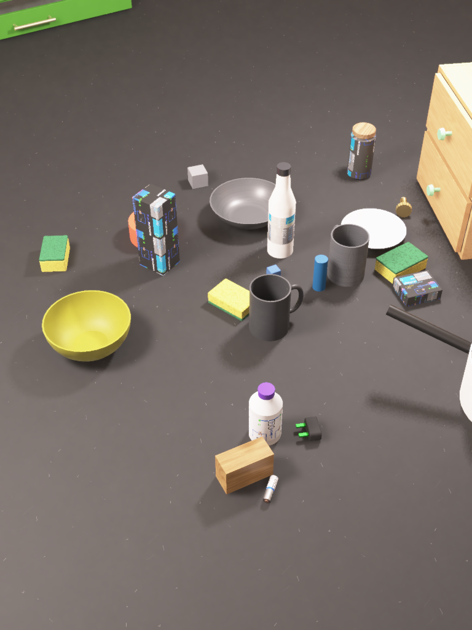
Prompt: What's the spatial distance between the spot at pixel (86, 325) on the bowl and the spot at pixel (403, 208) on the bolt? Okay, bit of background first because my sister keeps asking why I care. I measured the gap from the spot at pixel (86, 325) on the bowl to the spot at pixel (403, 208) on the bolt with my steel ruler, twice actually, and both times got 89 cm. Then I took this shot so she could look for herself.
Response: 89 cm

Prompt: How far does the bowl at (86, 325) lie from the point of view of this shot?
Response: 187 cm

